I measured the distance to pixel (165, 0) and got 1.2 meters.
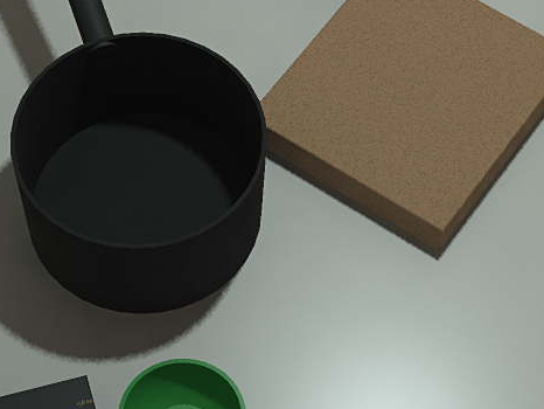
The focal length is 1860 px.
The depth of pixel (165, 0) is 1.2 meters.
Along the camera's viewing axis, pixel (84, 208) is 1.12 meters out.
